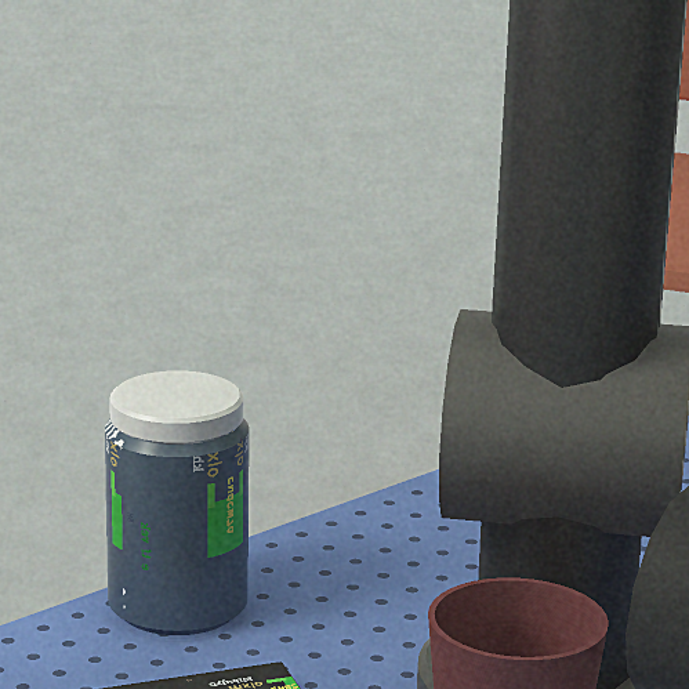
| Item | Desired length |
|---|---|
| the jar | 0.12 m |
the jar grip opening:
0.08 m.
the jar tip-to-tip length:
0.14 m.
